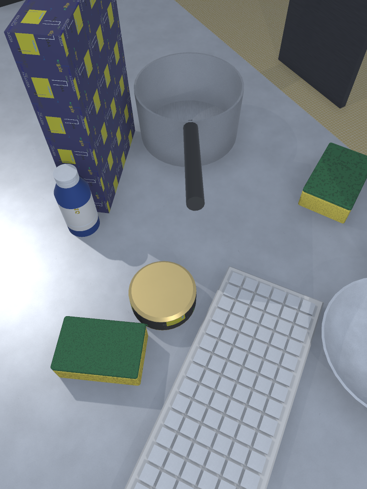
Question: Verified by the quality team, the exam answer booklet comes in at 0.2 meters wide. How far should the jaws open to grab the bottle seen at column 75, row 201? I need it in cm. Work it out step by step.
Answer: Distance from the camera: about 54.9 cm
Edges: (58, 206), (91, 193)
Size in the image = sqrt((91 - 58)^2 + (206 - 193)^2) = 35 px
Focal length: about 410 px
Real size = distance from the camera * size in the image / focal length = 54.9 * 35 / 410 = 4.7 cm
